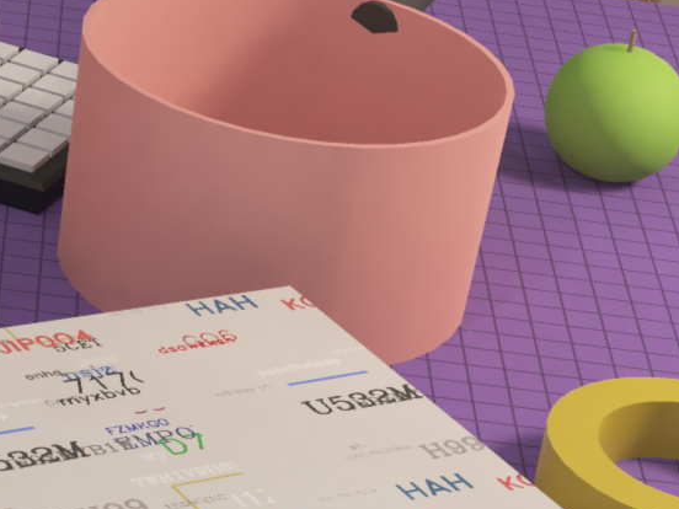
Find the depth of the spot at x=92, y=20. 126.4 cm.
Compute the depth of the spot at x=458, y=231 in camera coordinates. 124 cm.
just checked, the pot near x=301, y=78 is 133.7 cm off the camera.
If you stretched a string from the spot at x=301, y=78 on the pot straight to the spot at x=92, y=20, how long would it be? 11.9 cm.
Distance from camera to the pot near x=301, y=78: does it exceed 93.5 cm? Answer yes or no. Yes.
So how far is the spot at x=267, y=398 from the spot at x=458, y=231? 16.4 cm.
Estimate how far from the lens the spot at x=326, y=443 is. 106.8 cm.
